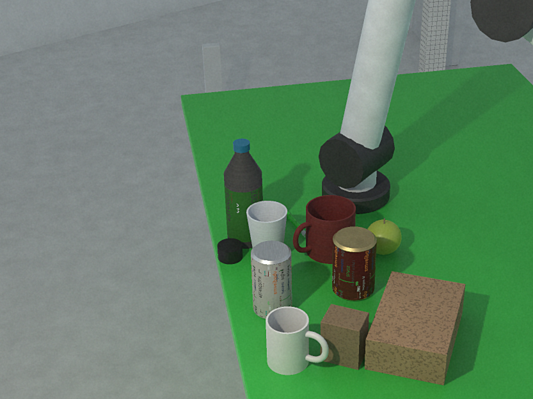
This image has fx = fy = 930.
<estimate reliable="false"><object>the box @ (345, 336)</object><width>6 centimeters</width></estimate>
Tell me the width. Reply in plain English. It's about 7 centimeters across.
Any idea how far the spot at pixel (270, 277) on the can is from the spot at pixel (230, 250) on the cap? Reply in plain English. Approximately 20 centimeters.
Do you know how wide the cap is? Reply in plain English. 5 centimeters wide.
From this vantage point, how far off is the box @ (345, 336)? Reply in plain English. 142 centimeters.
